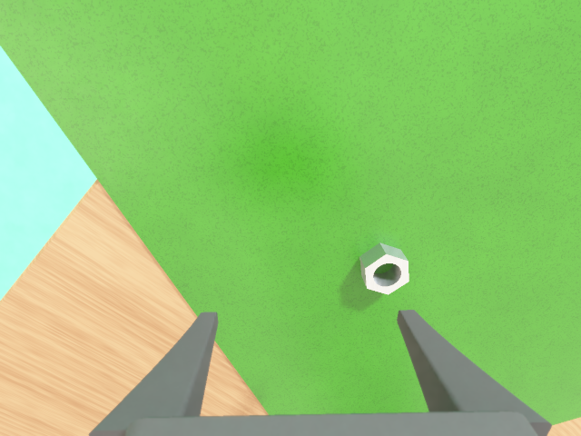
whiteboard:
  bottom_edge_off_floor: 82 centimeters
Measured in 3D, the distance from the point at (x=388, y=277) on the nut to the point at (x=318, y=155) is 9 centimeters.
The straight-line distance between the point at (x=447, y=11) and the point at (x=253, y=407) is 28.9 centimeters.
